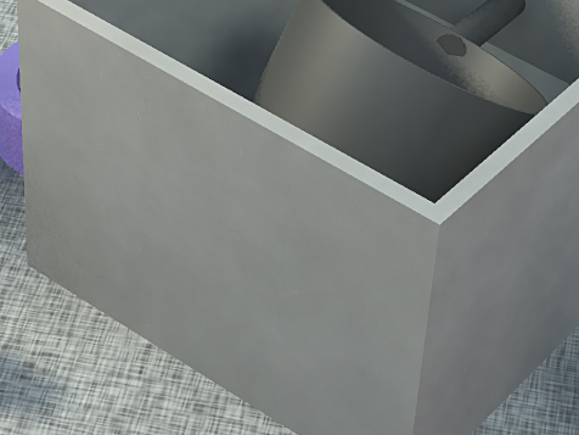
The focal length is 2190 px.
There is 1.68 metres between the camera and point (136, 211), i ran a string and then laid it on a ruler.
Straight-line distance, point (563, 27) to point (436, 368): 0.52 metres.
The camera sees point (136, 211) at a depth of 1.68 metres.
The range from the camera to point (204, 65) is 1.87 metres.
